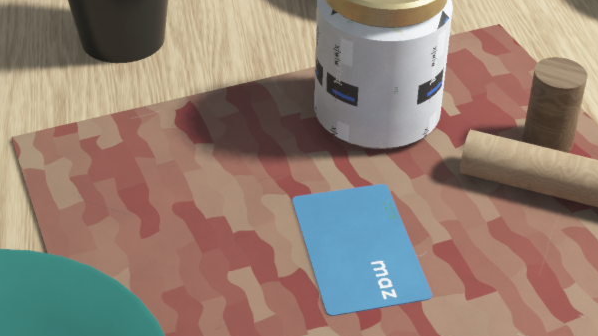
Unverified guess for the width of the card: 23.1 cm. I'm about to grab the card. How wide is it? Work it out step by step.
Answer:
Depth ≈ 56.0 cm
Edge pixels: (311, 263), (407, 234)
Apparent size = √((407 - 311)² + (263 - 234)²) = 100 px
Focal length ≈ 1080 px
Real size = depth × apparent size / focal length = 56.0 × 100 / 1080 = 5.2 cm
